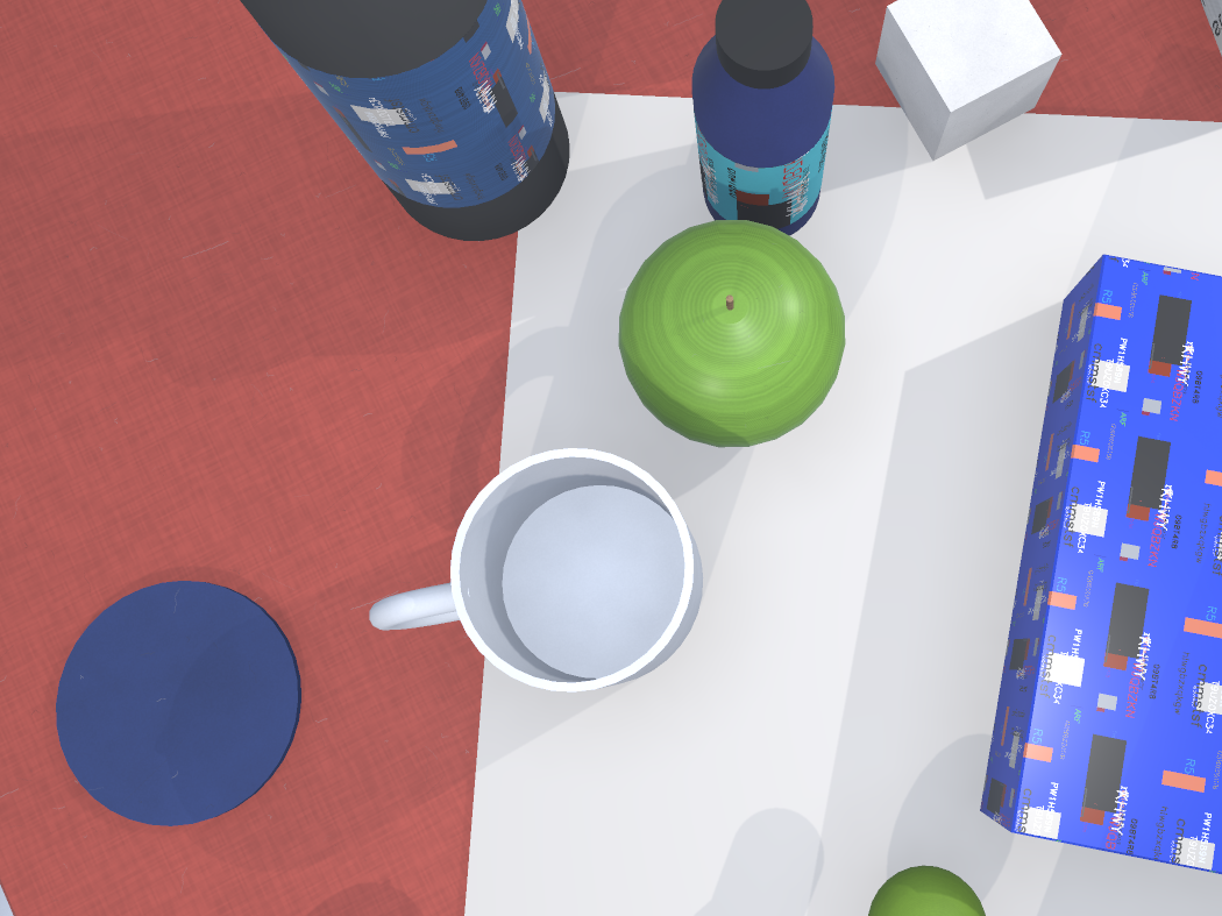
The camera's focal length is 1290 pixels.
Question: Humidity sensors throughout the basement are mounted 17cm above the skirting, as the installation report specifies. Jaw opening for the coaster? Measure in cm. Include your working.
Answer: Depth ≈ 49.5 cm
Edge pixels: (56, 703), (300, 703)
Apparent size = 300 - 56 = 244 px
Actual size = depth * apparent size / focal length = 49.5 * 244 / 1290 = 9.4 cm
